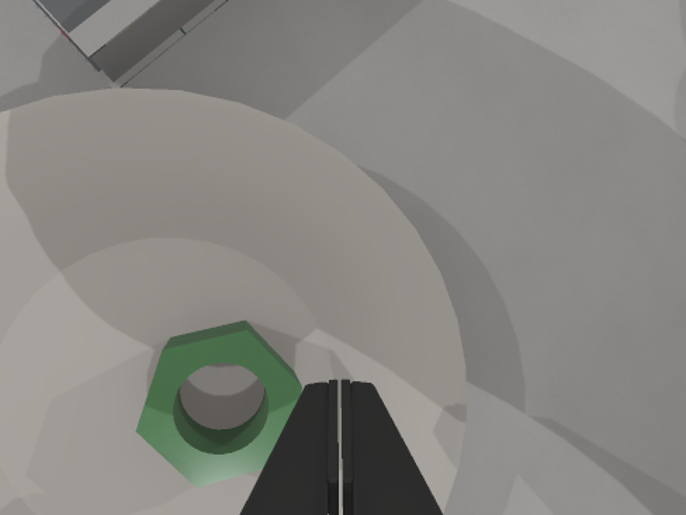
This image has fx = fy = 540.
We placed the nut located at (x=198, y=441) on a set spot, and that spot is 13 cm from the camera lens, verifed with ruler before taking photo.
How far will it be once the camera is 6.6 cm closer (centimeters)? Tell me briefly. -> That would be 6.4 cm.
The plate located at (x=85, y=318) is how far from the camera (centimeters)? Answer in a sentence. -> The camera is separated from the plate located at (x=85, y=318) by 13.6 cm.
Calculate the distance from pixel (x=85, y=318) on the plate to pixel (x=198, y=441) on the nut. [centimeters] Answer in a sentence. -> The direct distance between pixel (x=85, y=318) on the plate and pixel (x=198, y=441) on the nut works out to 4.1 cm.
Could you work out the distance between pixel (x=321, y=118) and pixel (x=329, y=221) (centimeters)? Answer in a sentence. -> The direct distance between pixel (x=321, y=118) and pixel (x=329, y=221) works out to 3.1 cm.
